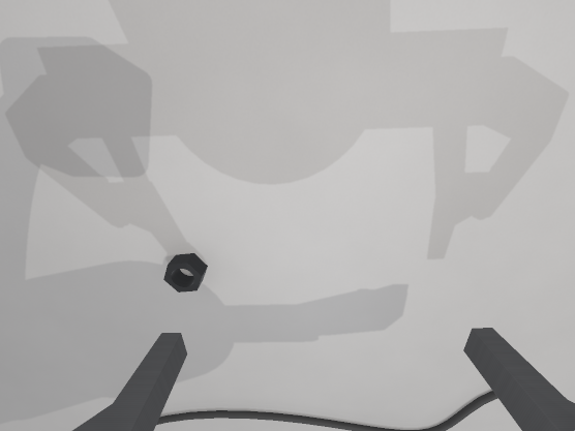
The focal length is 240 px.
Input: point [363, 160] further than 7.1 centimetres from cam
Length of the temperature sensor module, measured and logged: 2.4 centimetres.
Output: yep
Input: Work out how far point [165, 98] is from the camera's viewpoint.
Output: 8.9 centimetres
